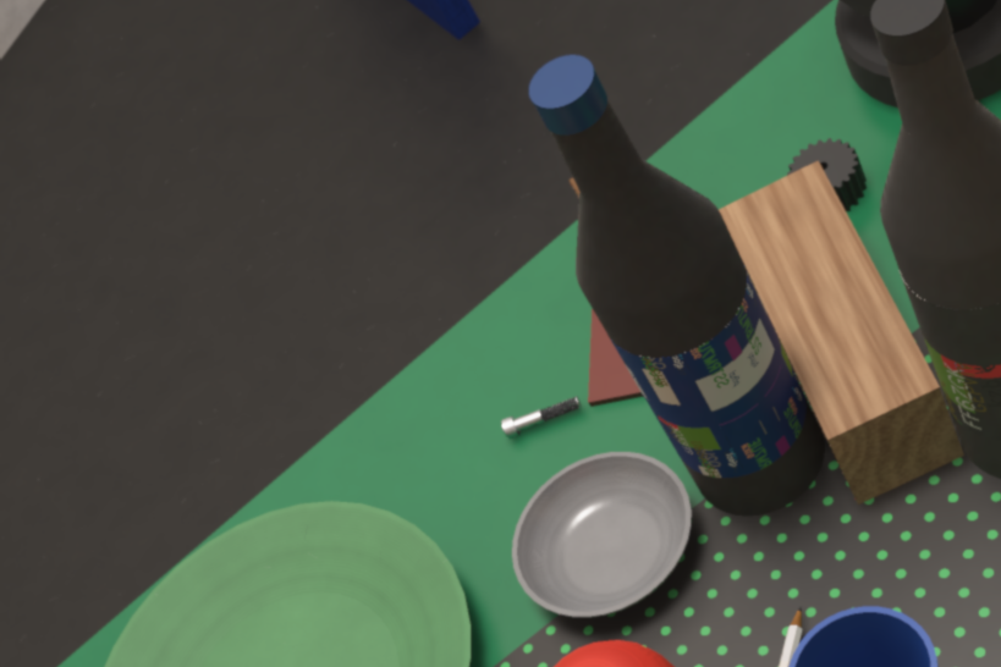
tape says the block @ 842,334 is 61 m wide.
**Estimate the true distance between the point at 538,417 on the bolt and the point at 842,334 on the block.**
207 mm.

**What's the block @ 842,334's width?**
That 61 m doesn't fit this picture. I'd estimate 61 mm.

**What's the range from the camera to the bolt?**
1099 mm.

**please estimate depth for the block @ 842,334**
978 mm.

